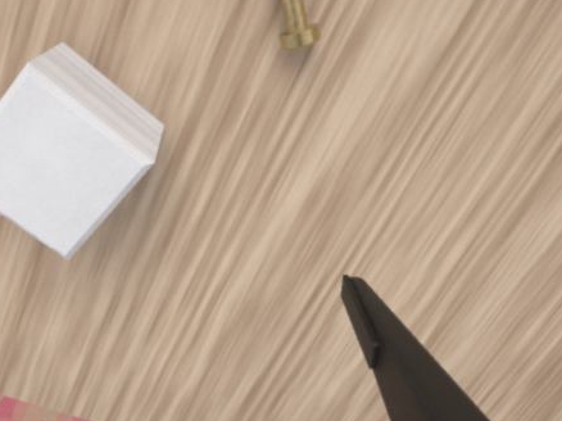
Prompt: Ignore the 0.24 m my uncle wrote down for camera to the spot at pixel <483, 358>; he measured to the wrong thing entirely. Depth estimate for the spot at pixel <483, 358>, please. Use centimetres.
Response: 18.3 cm

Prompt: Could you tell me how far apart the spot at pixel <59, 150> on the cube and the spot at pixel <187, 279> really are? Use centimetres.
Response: 6.4 cm

